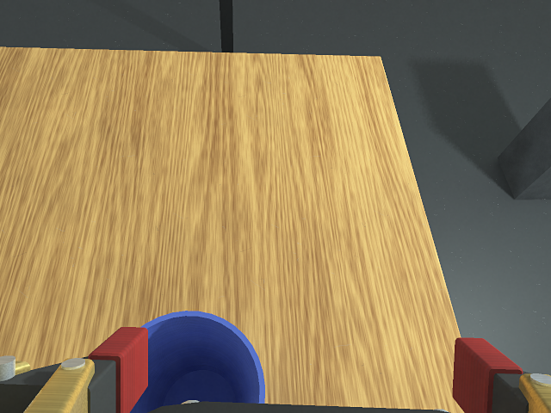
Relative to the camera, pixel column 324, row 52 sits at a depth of 1767 millimetres.
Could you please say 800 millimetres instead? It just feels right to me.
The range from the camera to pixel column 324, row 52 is 1767 millimetres.
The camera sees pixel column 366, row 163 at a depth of 436 millimetres.
